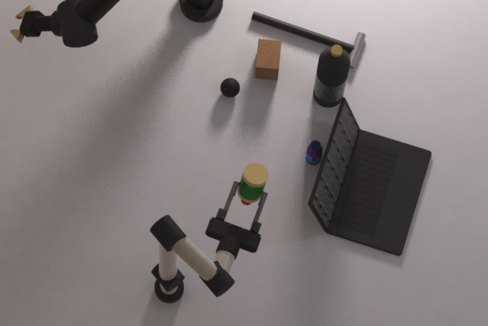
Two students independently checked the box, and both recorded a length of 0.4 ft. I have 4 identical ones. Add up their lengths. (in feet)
It works out to 1.6 ft.

